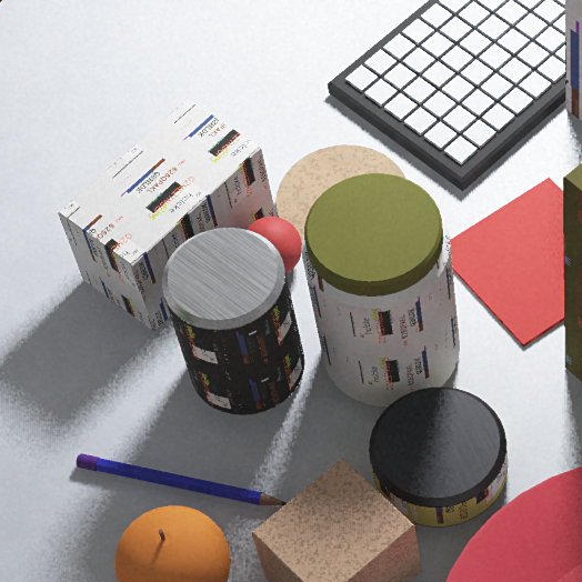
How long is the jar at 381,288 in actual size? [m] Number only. 0.145
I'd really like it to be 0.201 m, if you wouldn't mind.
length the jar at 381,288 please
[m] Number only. 0.145
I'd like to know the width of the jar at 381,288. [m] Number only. 0.086
